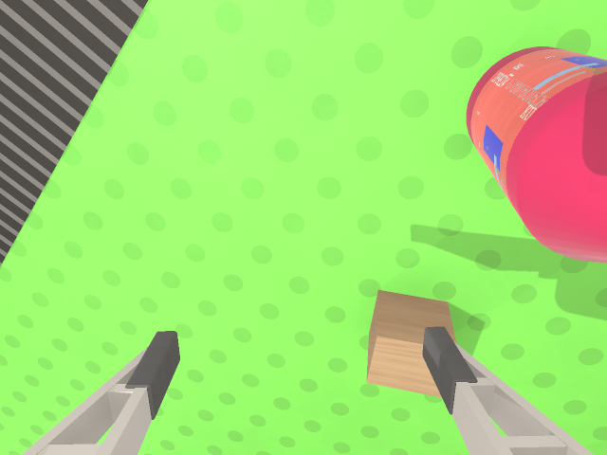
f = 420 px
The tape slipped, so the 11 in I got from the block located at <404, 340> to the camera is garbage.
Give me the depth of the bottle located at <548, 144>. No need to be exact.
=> Depth: 5 in.
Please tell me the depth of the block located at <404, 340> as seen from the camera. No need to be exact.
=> Around 9 in.
